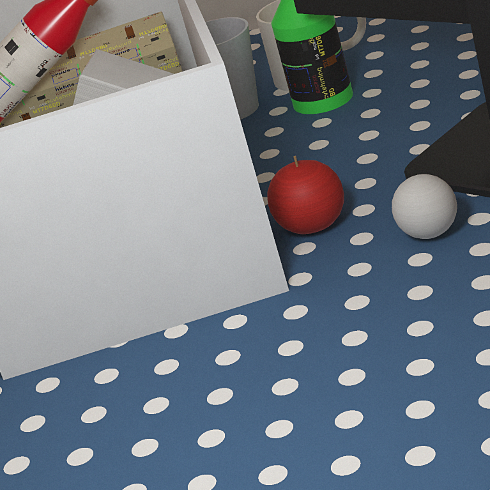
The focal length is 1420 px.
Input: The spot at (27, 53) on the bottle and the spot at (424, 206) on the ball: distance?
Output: 0.4 m
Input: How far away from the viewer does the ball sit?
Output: 1.22 m
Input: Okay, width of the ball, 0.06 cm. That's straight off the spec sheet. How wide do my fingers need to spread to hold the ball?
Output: Roughly 0.06 m. The 0.06 cm figure must have the wrong number or unit.
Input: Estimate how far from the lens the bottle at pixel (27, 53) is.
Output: 1.33 m
